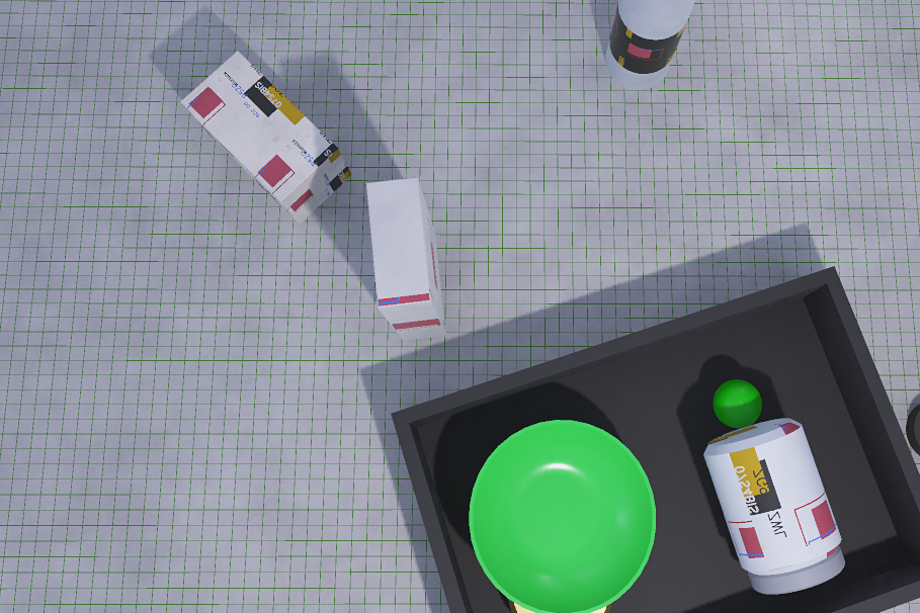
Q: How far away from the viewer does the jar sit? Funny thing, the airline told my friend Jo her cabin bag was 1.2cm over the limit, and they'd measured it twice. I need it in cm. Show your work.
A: Actual size ≈ 12.5 cm
Edges: (748, 425), (803, 588)
Size in pixels = √((803 - 748)² + (588 - 425)²) = 172 px
Focal length ≈ 1040 px
Depth = focal length × actual size / size in pixels = 1040 × 12.5 / 172 = 75.6 cm
